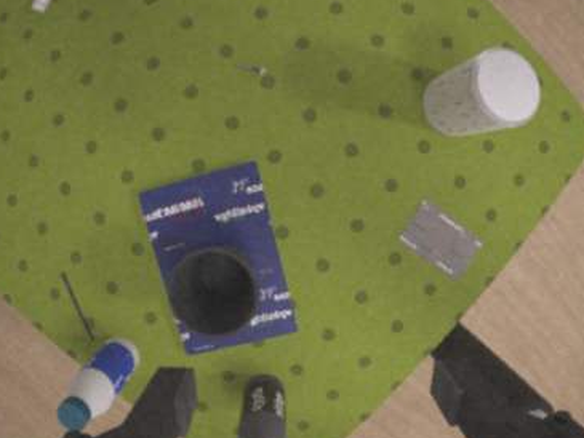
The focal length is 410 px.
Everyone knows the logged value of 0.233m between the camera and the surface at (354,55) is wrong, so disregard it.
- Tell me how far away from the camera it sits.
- 0.397m
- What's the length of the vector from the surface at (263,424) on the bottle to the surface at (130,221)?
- 0.243m
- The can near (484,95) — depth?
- 0.284m
